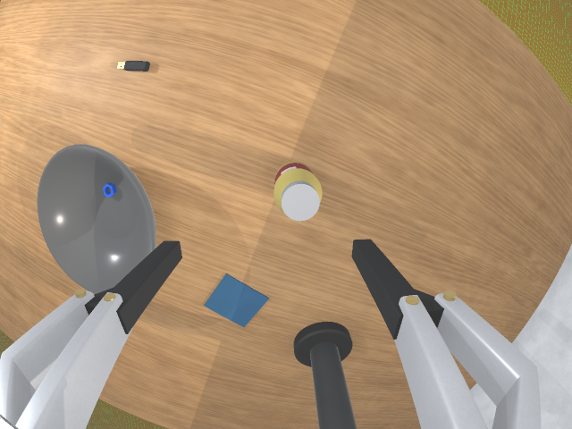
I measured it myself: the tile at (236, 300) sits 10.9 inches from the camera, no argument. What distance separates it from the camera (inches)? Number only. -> 10.9
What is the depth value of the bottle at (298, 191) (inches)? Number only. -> 6.4
